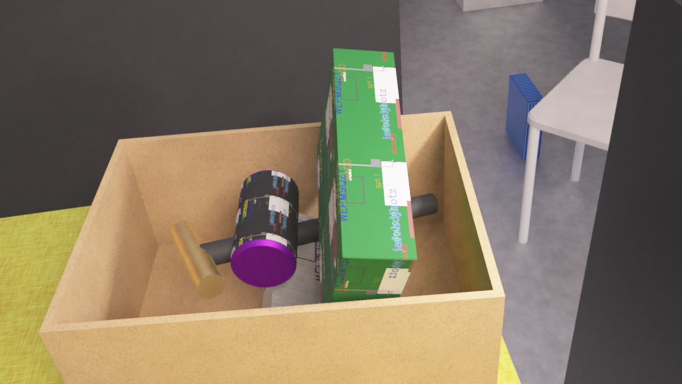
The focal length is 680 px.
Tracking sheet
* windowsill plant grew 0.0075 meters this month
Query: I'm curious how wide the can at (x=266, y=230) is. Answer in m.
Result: 0.063 meters
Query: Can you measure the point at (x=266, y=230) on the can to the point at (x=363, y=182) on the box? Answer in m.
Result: 0.141 meters
